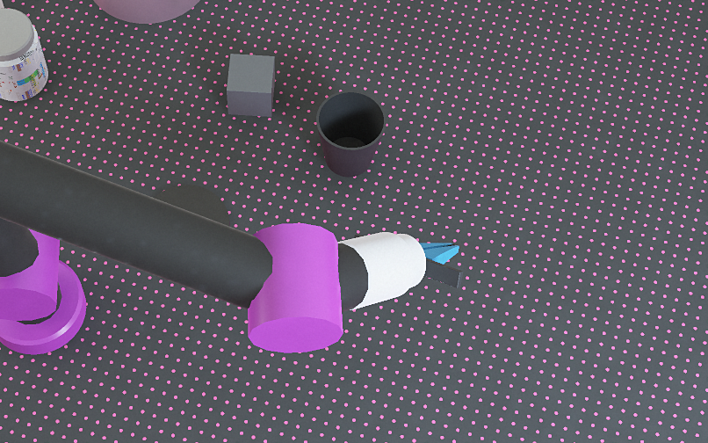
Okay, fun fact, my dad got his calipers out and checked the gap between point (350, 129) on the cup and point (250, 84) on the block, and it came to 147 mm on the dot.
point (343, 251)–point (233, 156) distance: 452 mm
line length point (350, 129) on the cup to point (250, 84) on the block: 147 mm
